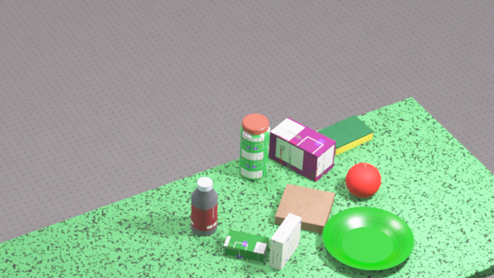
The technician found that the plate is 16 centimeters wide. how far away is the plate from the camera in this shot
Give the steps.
True size = 16.0 cm (from the question)
Endpoints: (322, 238), (413, 238)
Size in pixels = 413 − 322 = 91 px
Focal length ≈ 1430 px
Depth = focal length × true size ÷ size in pixels = 1430 × 16.0 ÷ 91 = 251.4 cm
